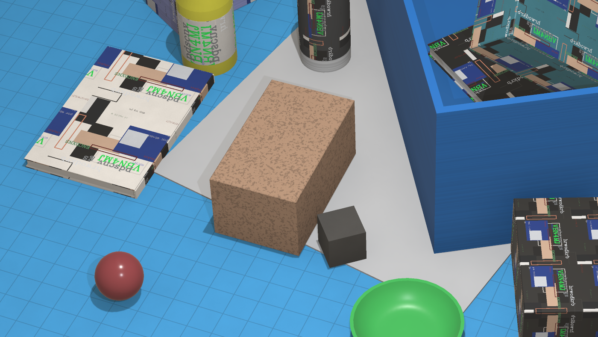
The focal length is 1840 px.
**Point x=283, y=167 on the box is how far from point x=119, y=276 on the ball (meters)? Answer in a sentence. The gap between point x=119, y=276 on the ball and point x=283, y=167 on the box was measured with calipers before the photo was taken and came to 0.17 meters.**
Measured in 3D, the distance from point x=119, y=276 on the ball to point x=283, y=167 on the box is 0.17 meters.

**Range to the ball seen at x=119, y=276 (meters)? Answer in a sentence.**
The ball seen at x=119, y=276 sits 1.55 meters from the camera.

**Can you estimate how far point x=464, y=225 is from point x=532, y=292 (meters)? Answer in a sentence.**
In the real scene, point x=532, y=292 and point x=464, y=225 are separated by 0.12 meters, point to point.

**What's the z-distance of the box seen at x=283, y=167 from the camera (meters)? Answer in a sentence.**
Along the camera's viewing axis, the box seen at x=283, y=167 is 1.59 meters out.

